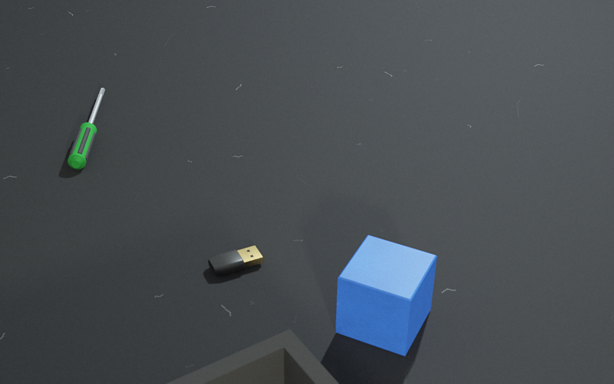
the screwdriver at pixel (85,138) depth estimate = 61.6 cm
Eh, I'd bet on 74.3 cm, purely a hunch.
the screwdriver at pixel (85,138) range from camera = 61.6 cm
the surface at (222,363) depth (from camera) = 36.2 cm
